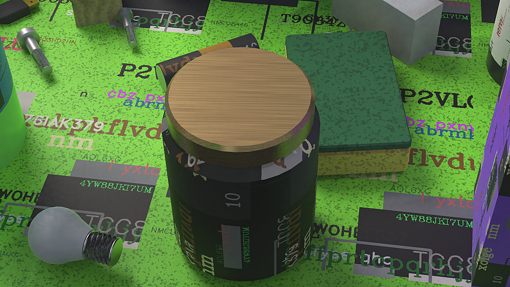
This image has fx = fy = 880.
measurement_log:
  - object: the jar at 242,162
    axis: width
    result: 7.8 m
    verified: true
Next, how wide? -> That 7.8 m doesn't fit this picture. I'd estimate 7.8 centimetres.
